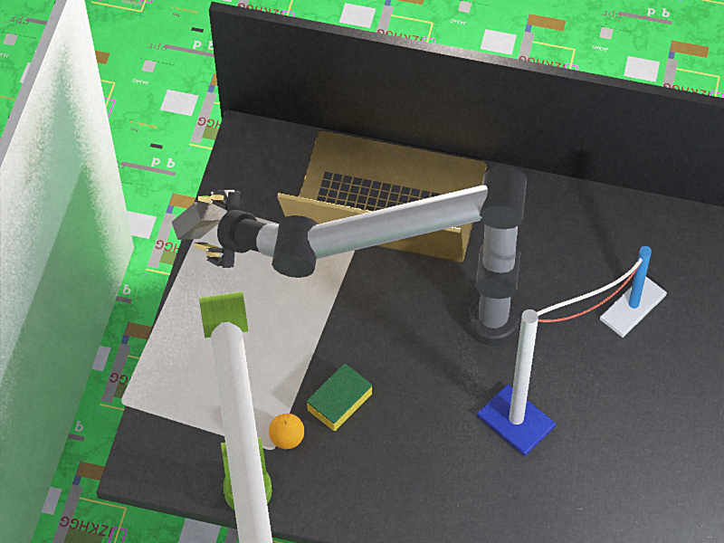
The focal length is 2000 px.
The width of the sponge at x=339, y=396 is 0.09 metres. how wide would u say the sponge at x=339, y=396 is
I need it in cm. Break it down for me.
Actual size: about 9.0 cm (given)
There's nothing to calculate: the width is 9.0 cm.
